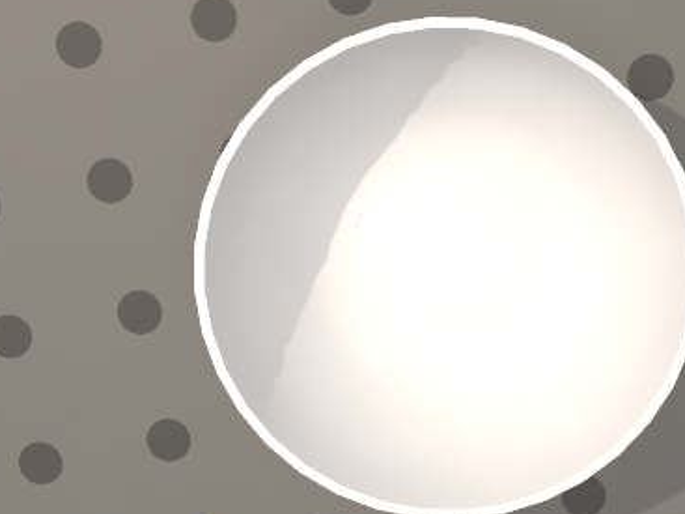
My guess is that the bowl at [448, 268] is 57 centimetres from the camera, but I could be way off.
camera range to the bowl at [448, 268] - 36 centimetres
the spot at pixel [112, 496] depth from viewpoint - 39 centimetres
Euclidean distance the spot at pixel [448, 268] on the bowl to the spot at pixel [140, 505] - 14 centimetres
